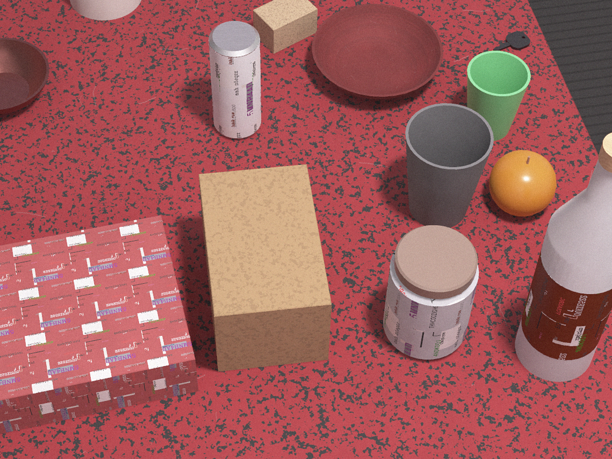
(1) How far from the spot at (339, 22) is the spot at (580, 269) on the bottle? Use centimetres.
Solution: 52.6
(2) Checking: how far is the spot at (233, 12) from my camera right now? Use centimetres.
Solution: 148.4
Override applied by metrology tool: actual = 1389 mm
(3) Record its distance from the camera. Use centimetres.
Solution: 138.9
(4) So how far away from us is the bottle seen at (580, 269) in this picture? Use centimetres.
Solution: 96.9
